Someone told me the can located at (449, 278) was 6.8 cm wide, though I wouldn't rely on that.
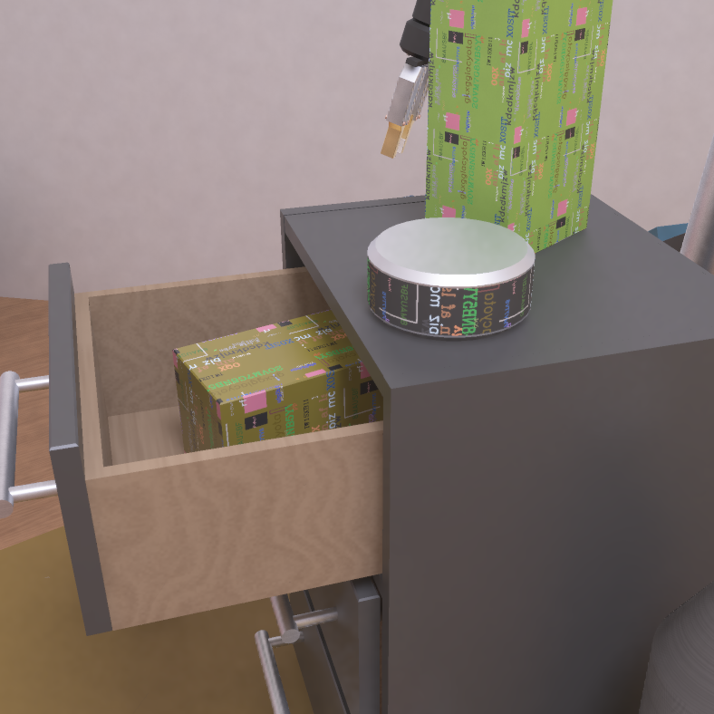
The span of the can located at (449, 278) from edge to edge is 8.1 cm.
